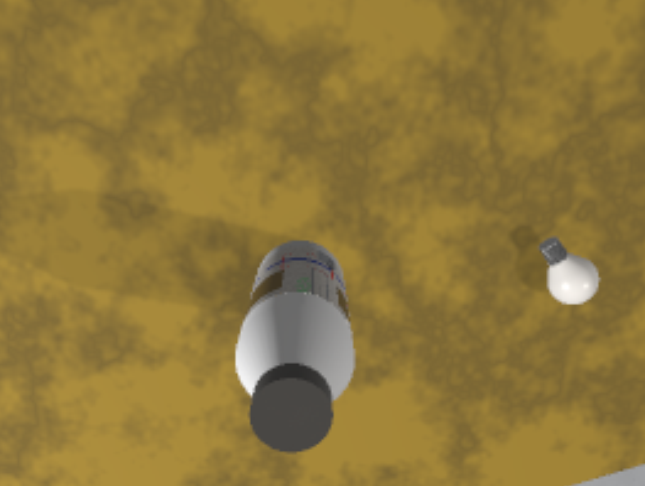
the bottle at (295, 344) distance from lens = 10 inches
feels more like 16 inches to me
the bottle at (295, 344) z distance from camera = 10 inches
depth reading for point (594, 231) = 15 inches
